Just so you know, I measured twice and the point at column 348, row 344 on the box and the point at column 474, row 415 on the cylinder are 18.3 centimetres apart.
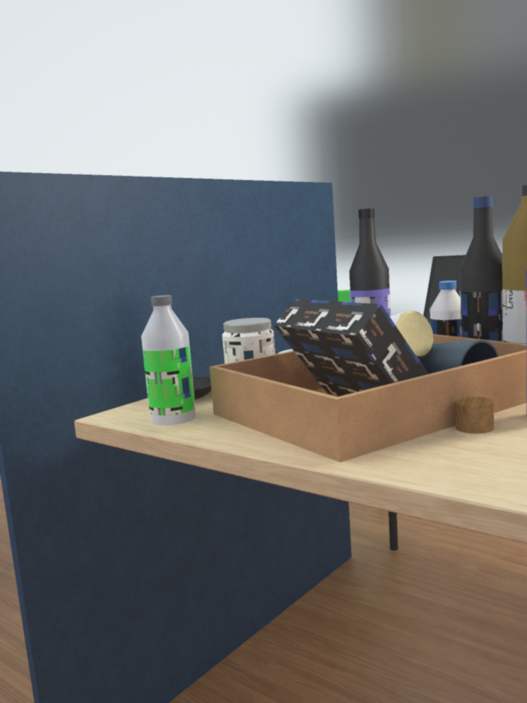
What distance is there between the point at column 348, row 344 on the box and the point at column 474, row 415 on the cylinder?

18.3 centimetres.

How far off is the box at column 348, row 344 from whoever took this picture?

~86.4 centimetres.

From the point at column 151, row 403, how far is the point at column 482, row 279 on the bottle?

~55.8 centimetres.

